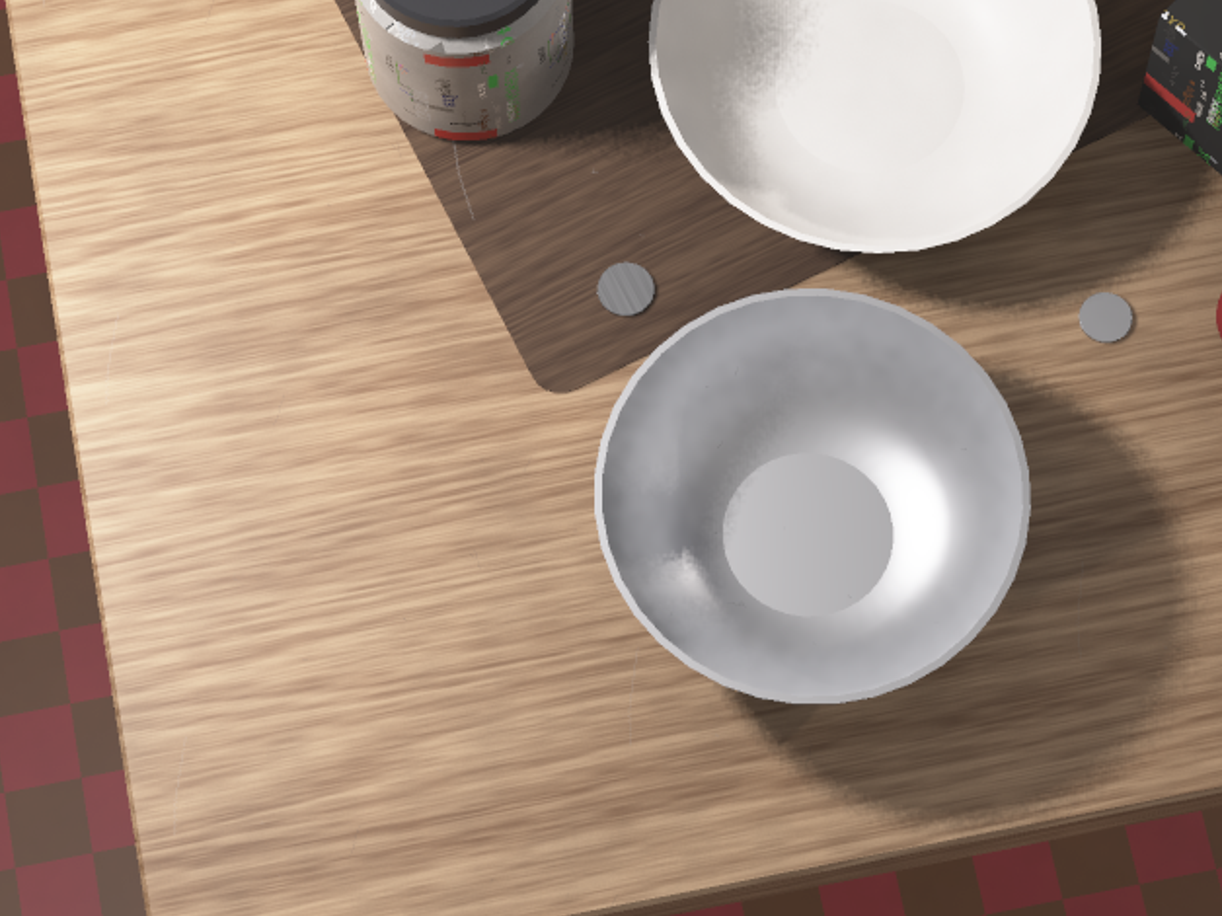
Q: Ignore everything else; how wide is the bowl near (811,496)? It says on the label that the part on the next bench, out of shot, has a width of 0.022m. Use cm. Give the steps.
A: Depth: about 162.5 cm
Opposite edges: (595, 496), (1030, 496)
Size in the image = 1030 - 595 = 435 px
Focal length: about 4190 px
Actual size = depth * size in the image / focal length = 162.5 * 435 / 4190 = 16.9 cm
